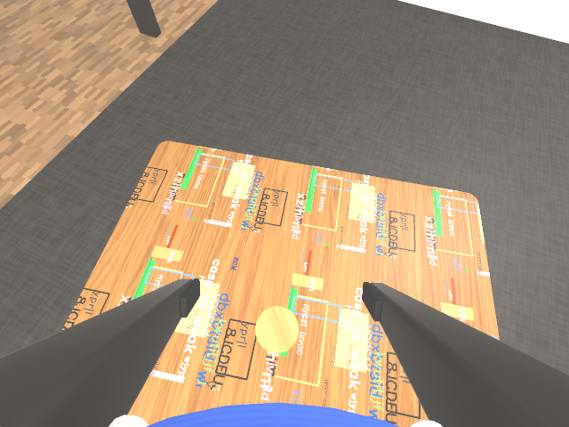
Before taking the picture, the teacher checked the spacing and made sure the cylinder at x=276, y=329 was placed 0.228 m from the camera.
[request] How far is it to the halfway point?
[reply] 0.114 m
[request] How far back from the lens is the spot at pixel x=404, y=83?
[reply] 0.431 m
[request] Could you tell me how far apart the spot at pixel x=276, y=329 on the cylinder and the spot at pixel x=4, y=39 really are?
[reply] 2.393 m
